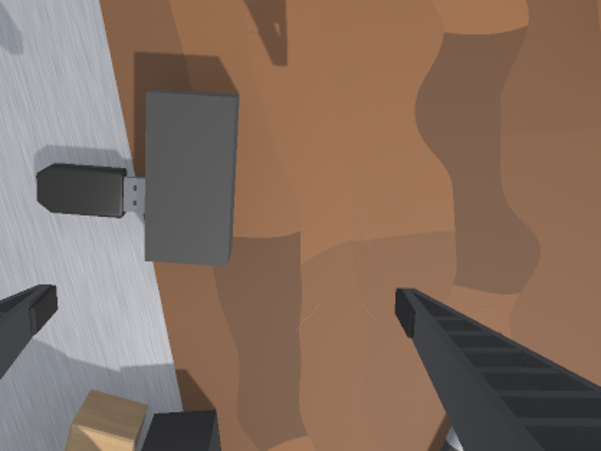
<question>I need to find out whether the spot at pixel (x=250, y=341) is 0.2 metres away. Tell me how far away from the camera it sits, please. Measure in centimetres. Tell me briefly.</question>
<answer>Approximately 25.3 cm.</answer>
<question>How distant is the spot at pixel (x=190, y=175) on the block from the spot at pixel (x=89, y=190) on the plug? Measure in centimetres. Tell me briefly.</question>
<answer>4.5 cm</answer>
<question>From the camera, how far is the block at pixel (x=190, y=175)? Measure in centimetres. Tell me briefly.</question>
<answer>Maybe 21.2 cm.</answer>
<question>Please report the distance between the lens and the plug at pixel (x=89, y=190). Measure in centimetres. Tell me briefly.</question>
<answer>Roughly 22.4 cm.</answer>
